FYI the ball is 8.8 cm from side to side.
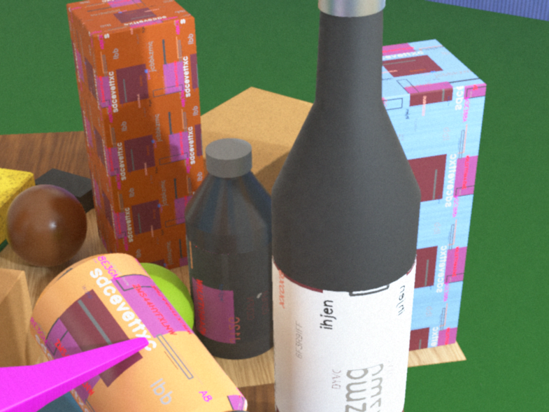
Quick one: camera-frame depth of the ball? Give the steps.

Real size = 8.8 cm (your figure)
Edges: (4, 225), (87, 225)
Size in pixels = 87 − 4 = 83 px
Focal length ≈ 950 px
Distance from the camera = focal length × real size ÷ size in pixels = 950 × 8.8 ÷ 83 = 100.7 cm
